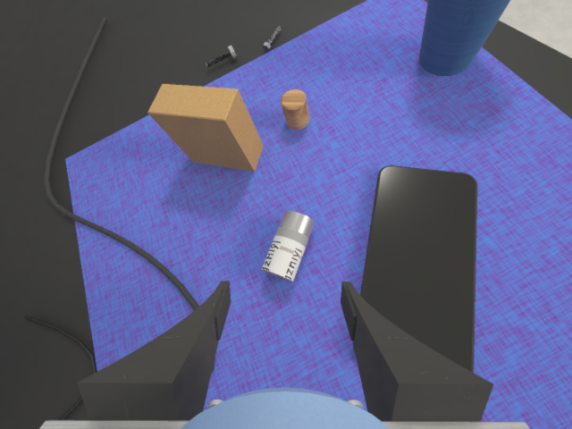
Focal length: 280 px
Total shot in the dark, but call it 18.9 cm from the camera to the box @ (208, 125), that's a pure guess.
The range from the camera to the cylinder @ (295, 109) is 25.1 cm.
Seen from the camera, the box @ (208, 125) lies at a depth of 21.4 cm.
